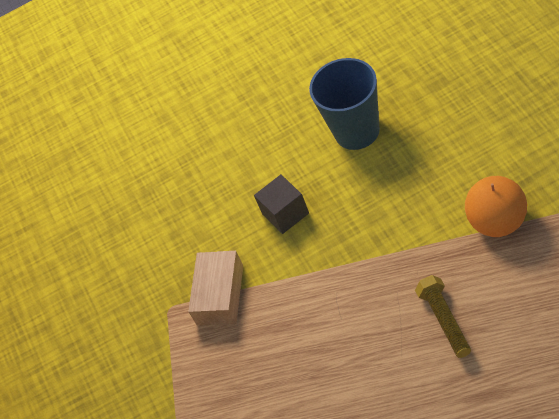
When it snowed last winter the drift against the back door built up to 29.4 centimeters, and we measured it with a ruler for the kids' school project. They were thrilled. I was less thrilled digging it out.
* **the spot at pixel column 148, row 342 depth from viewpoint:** 125.6 centimeters
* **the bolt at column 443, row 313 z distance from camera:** 116.9 centimeters
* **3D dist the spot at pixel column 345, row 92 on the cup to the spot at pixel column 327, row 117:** 6.1 centimeters
